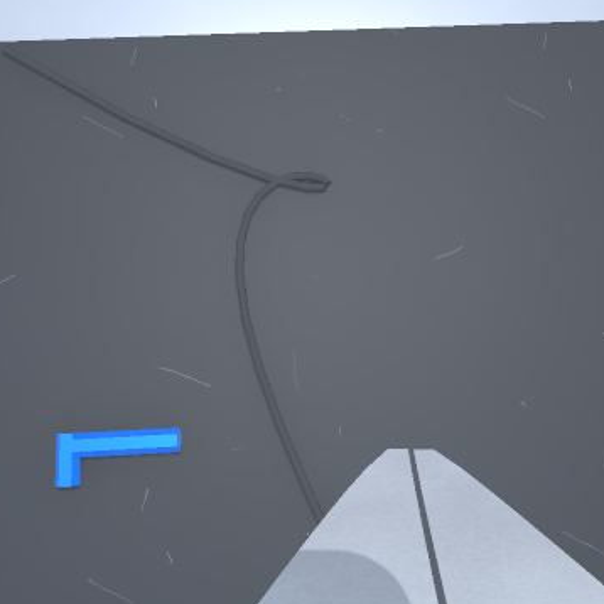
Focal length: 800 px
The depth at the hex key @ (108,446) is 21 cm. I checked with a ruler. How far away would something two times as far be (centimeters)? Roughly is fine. 42
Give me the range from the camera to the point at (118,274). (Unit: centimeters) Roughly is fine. 22
